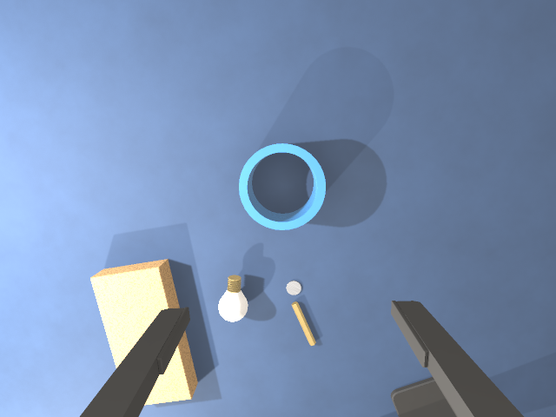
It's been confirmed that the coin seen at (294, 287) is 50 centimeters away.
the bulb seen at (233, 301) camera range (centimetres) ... 47
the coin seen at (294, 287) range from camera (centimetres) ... 50
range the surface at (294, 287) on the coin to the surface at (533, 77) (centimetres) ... 45
